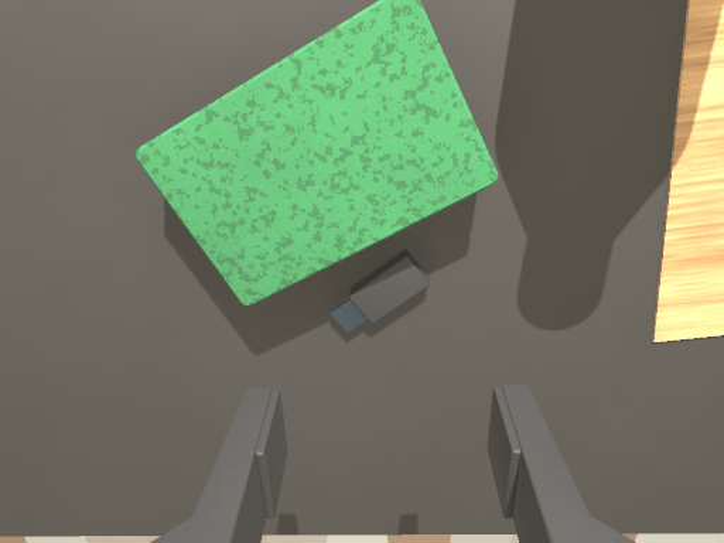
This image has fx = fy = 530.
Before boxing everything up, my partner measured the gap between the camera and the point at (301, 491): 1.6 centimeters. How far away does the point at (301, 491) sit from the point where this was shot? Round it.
It looks closer to 28 centimeters, so I'd double-check that 1.6 centimeters.
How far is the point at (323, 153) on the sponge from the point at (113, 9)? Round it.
My estimate is 9 centimeters.
